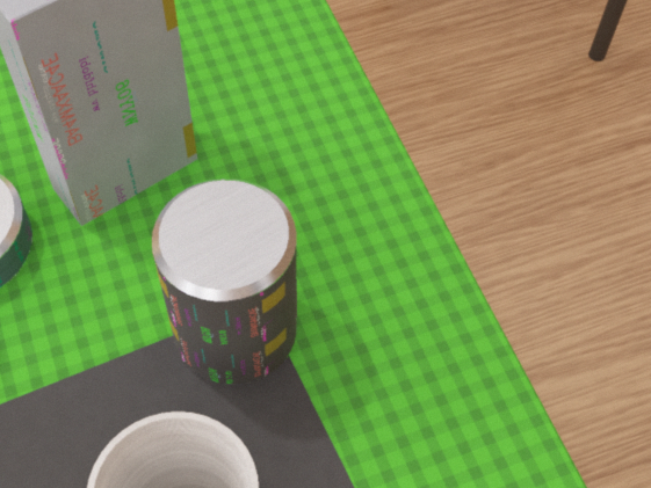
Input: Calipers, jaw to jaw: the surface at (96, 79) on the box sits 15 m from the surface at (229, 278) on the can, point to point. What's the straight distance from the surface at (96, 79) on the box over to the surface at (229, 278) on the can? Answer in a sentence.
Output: 15 m can't be right. It looks like about 15 cm.
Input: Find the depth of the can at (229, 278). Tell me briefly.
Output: Somewhere near 48 cm.
